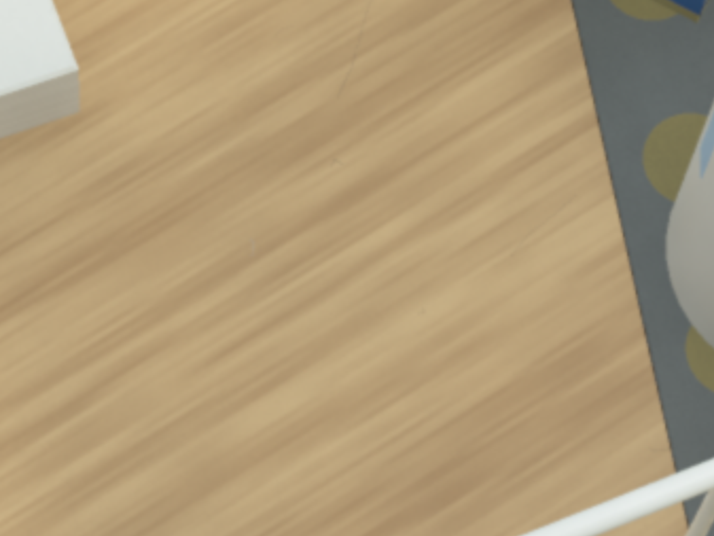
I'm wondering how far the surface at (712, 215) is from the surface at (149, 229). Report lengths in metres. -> 0.138
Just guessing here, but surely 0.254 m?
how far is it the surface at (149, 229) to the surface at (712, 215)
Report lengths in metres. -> 0.138
